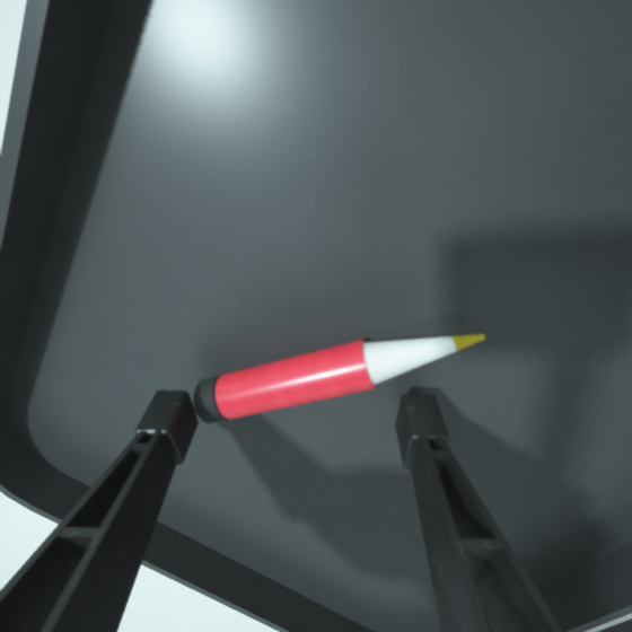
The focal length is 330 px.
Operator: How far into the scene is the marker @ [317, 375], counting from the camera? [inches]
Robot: ~3.9 in
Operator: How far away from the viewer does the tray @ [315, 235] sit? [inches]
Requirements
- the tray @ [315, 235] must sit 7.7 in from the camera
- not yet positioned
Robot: ~3.8 in
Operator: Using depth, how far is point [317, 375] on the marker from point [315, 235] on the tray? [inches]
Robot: ~1.6 in
